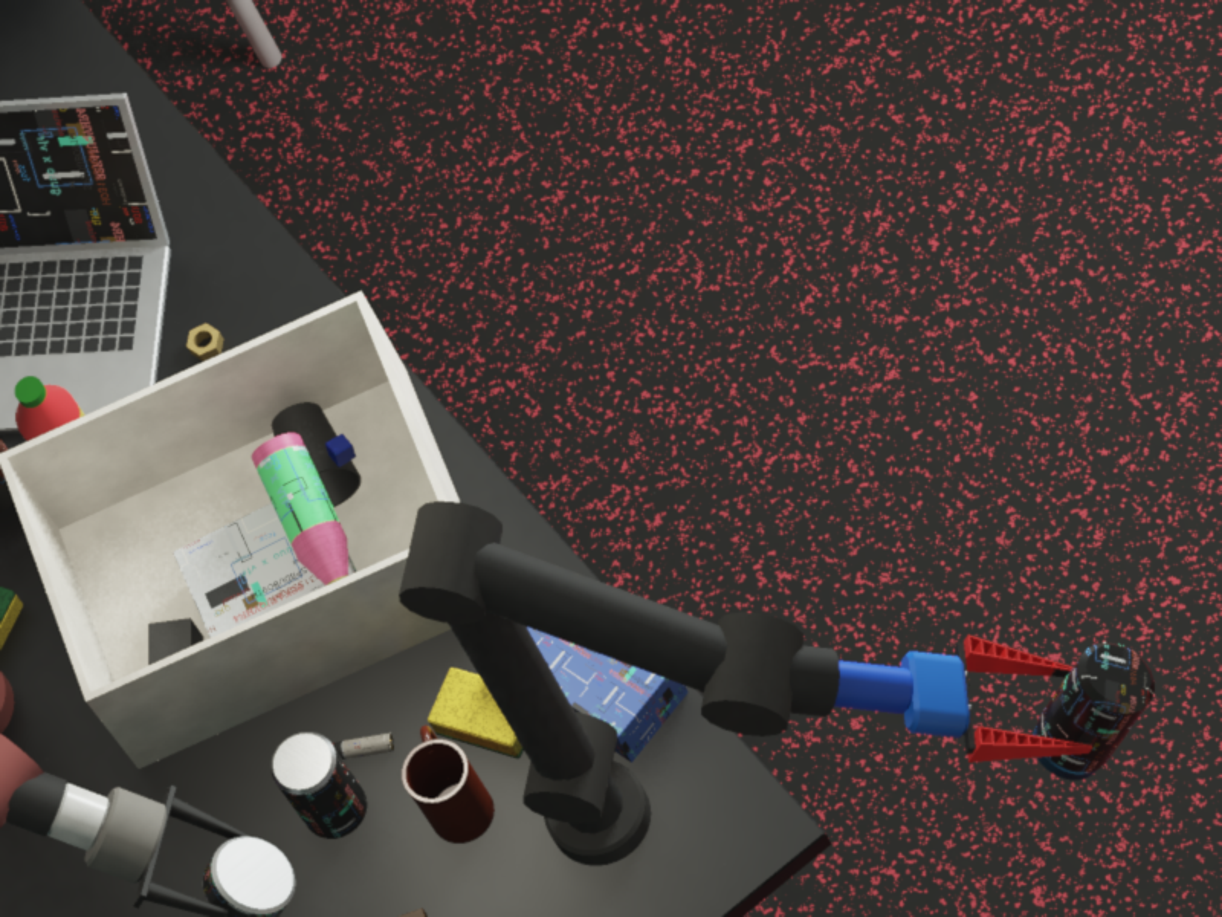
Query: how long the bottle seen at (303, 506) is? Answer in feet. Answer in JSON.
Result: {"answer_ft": 0.5}
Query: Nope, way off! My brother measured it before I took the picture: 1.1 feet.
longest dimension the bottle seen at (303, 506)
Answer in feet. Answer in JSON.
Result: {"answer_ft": 1.1}
